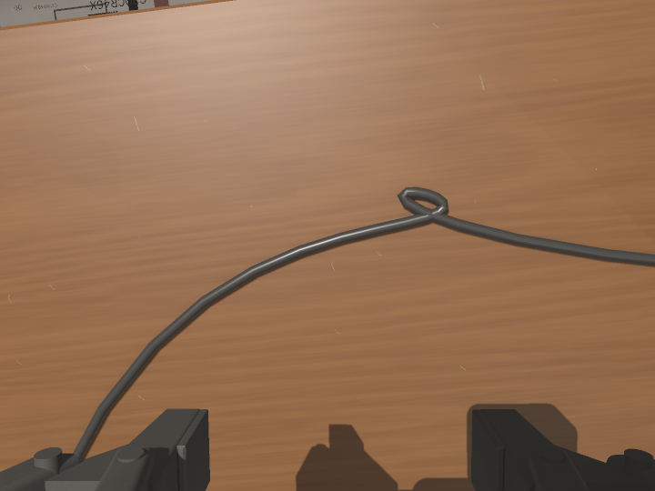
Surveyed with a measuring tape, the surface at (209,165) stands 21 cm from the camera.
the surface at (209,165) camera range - 21 cm
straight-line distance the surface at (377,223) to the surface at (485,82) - 6.9 cm
